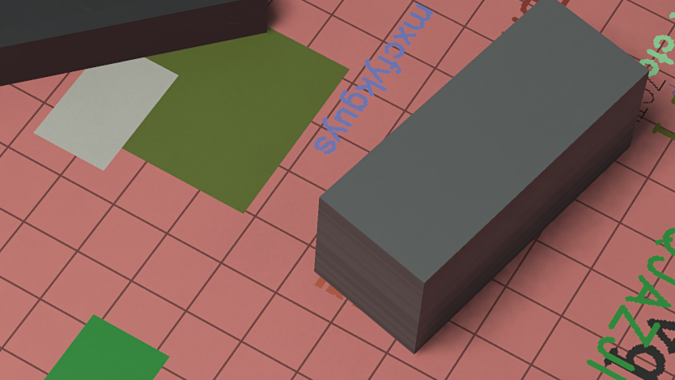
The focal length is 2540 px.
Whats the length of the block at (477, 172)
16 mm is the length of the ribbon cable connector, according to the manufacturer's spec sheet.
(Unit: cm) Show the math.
Distance from the camera: about 46.7 cm
Edges: (344, 296), (610, 40)
Size in pixels = sqrt((610 - 344)^2 + (296 - 40)^2) = 369 px
True size = distance from the camera * size in pixels / focal length = 46.7 * 369 / 2540 = 6.8 cm
